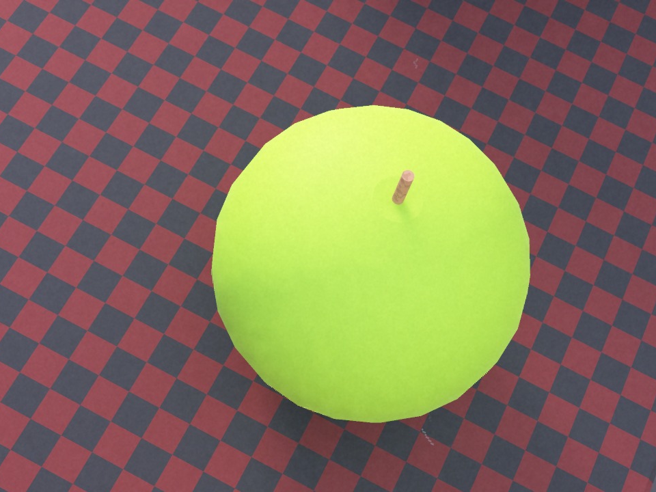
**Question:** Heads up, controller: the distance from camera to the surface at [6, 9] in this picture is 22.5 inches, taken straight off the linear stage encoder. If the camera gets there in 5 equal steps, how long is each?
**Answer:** 4.5 inches

